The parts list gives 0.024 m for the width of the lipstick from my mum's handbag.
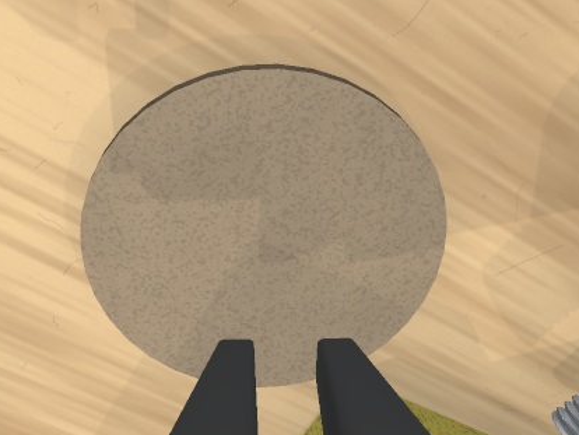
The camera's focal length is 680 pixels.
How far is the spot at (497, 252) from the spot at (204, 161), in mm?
81
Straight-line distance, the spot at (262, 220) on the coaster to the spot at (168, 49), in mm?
46
